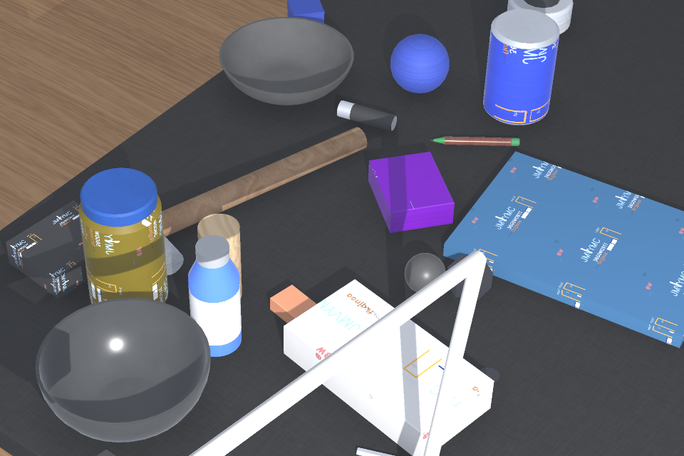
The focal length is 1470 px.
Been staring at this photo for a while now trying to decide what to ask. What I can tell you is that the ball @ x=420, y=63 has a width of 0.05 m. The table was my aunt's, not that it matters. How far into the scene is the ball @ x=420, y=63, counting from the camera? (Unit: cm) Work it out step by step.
Physical size ≈ 5.0 cm (given)
Opposite edges: (390, 63), (449, 63)
Size in pixels = 449 − 390 = 59 px
Distance from the camera = focal length × physical size ÷ size in pixels = 1470 × 5.0 ÷ 59 = 124.6 cm
